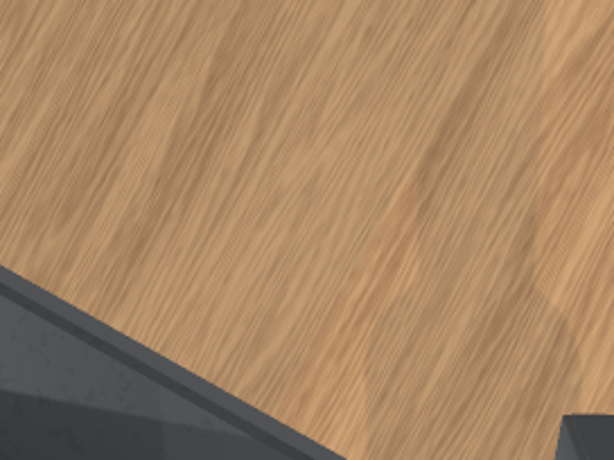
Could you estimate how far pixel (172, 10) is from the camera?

Pixel (172, 10) sits about 898 mm away.

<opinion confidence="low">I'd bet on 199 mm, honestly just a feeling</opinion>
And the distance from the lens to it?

898 mm, roughly.

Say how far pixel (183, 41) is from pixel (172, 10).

Straight line: 26 mm.

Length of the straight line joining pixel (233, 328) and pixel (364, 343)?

My estimate is 98 mm.

